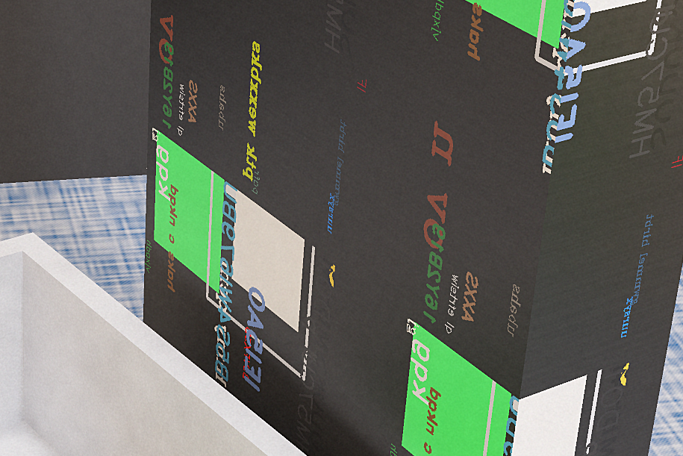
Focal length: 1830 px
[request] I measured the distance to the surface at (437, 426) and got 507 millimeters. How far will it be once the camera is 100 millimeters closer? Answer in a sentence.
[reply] That would be 407 millimeters.
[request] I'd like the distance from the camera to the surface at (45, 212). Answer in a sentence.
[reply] The depth is 827 millimeters.
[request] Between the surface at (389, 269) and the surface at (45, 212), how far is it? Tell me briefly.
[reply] Straight line: 351 millimeters.
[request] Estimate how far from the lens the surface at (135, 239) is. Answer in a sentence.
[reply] The depth is 810 millimeters.
